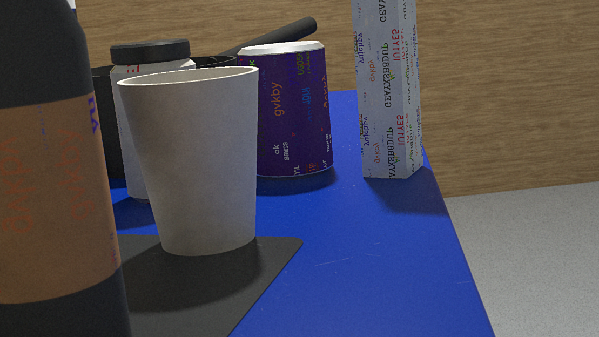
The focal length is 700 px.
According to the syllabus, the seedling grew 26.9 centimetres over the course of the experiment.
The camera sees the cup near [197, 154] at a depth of 40.3 centimetres.
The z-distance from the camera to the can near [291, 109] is 57.2 centimetres.
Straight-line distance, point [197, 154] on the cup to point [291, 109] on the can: 18.1 centimetres.
